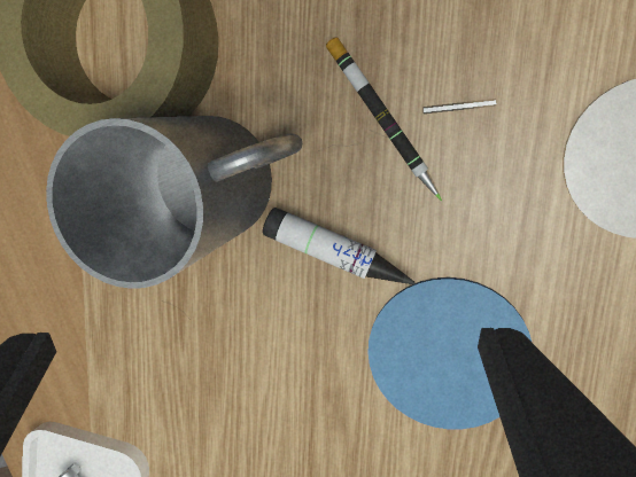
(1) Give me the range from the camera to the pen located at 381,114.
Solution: 12.2 in.
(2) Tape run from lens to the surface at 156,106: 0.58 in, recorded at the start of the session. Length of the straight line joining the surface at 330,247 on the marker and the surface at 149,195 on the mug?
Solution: 4.6 in.
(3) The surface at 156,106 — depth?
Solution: I think there's been a mix-up: it looks like 11.6 in, not 0.58 in.
